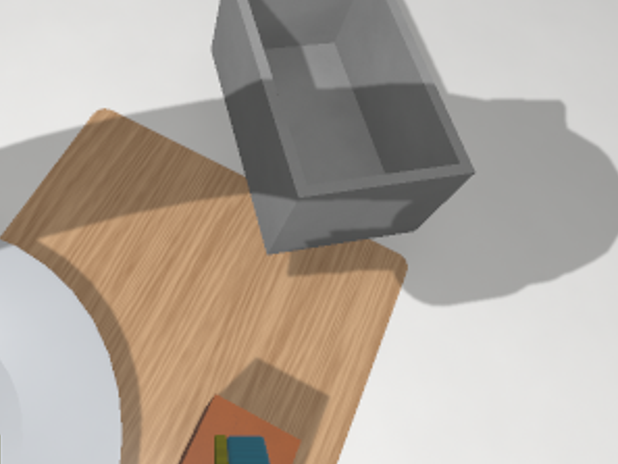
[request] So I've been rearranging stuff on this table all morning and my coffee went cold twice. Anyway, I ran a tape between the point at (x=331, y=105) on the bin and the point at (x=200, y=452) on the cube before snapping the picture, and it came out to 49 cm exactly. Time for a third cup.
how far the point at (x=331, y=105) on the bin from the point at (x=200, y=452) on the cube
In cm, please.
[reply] 49 cm
